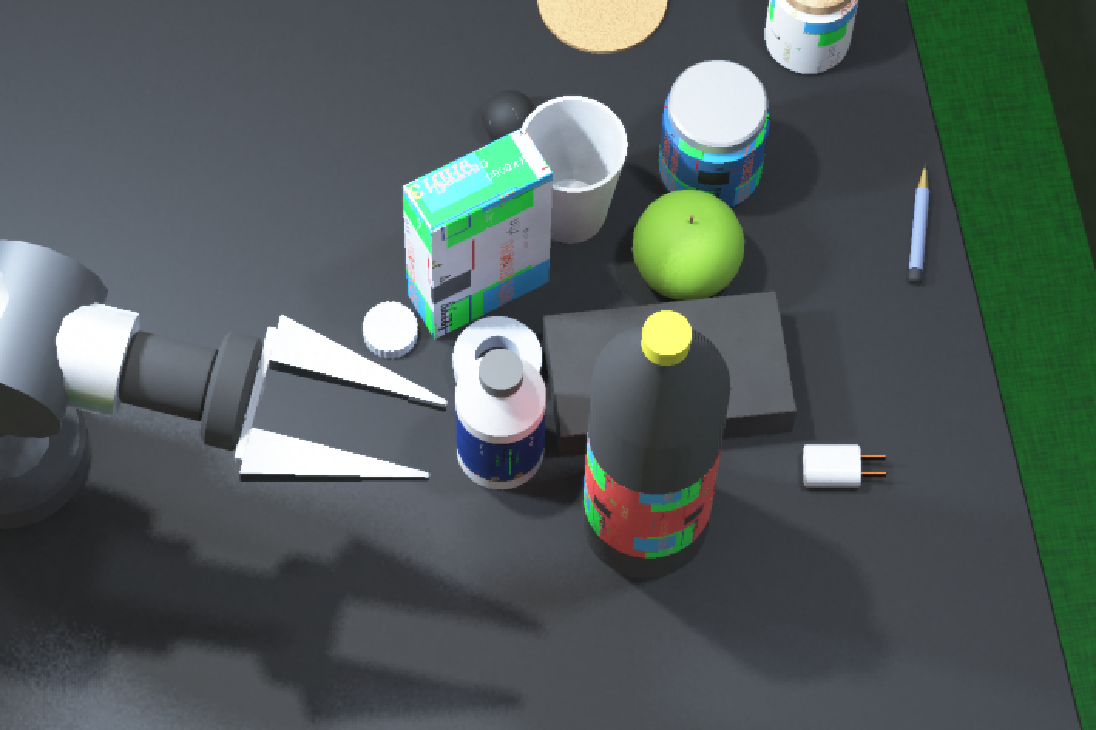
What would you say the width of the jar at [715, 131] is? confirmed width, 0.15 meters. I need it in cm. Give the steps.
True size ≈ 15.0 cm (your figure)
No estimate is needed, so the answer is 15.0 cm.
